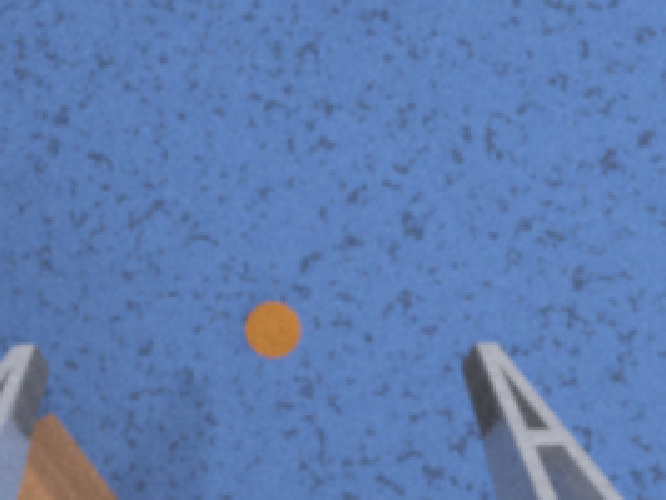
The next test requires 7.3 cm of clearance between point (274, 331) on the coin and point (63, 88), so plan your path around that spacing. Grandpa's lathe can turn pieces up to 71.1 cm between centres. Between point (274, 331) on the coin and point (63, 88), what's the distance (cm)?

14.4 cm

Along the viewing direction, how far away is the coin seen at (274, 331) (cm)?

22.6 cm

